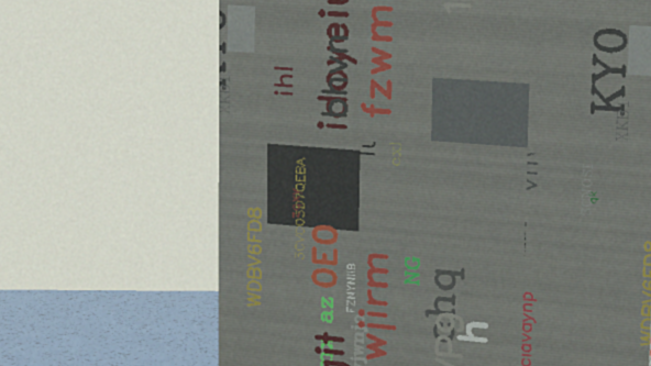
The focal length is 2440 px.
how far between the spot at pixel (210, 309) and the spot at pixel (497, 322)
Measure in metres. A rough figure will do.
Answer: approx. 4.39 meters
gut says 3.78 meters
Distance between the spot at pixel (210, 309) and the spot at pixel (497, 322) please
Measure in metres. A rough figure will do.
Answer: approx. 4.39 meters
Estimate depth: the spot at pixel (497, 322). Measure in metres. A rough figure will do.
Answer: approx. 0.35 meters
